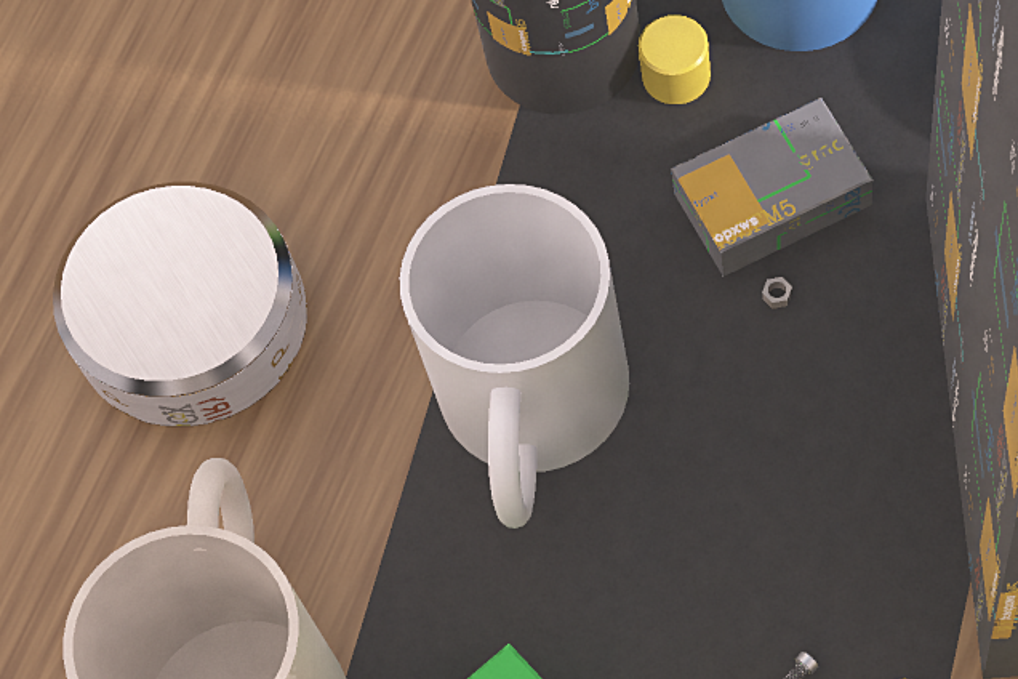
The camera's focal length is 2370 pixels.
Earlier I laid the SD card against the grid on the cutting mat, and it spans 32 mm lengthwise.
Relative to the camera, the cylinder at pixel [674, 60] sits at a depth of 879 mm.
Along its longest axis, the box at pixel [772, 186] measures 65 mm.
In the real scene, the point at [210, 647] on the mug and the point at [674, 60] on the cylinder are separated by 273 mm, point to point.
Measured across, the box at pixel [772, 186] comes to 44 mm.
